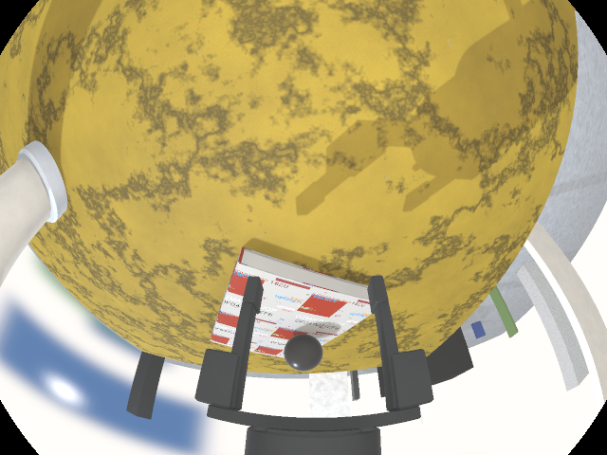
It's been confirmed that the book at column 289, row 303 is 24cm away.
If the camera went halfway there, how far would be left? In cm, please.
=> Going by the figure you gave, it's 12cm.
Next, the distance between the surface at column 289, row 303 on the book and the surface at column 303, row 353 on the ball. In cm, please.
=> 8.3cm
